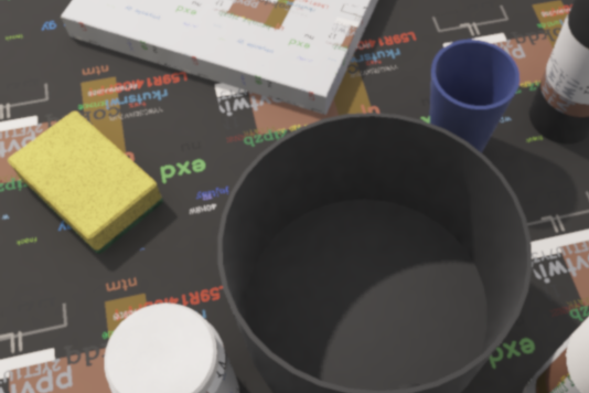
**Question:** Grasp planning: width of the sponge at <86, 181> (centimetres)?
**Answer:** That'd be about 7 centimetres.

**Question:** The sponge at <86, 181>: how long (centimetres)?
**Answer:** About 10.8 centimetres.

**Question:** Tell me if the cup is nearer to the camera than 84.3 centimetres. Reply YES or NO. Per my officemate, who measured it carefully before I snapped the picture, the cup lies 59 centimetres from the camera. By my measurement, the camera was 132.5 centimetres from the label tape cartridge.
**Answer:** YES

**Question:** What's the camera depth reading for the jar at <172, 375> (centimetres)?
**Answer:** 41.6 centimetres.

